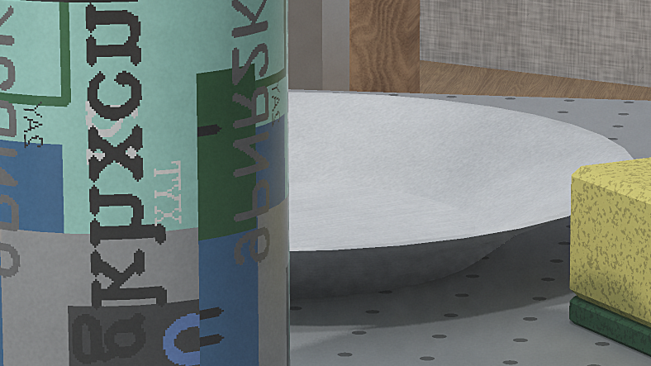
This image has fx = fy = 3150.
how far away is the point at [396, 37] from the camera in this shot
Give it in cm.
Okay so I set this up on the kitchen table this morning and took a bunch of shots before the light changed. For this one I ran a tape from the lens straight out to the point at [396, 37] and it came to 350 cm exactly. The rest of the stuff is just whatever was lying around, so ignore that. 350 cm.
